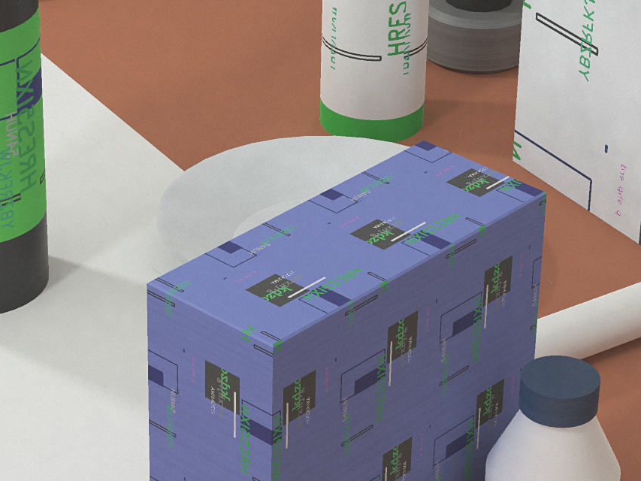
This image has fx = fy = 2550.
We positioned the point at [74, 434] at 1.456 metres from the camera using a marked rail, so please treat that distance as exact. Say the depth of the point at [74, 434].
It's 1.456 metres away.
